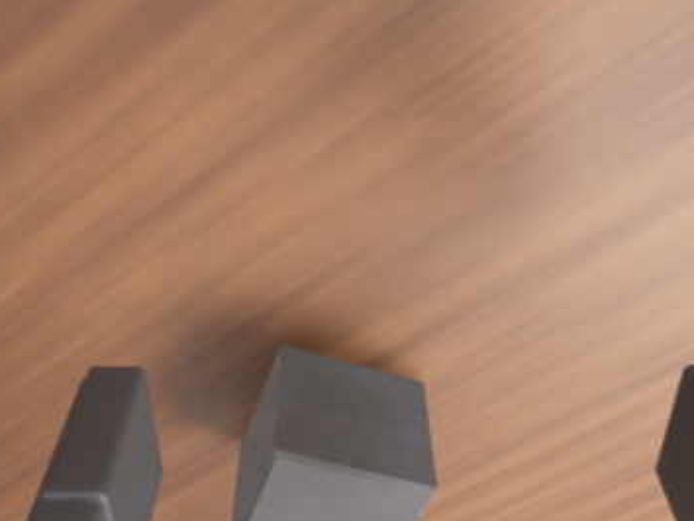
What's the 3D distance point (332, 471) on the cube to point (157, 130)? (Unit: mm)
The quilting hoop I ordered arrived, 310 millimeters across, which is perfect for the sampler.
Looks like 76 millimeters.
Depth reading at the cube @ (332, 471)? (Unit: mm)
I'd estimate 173 millimeters.
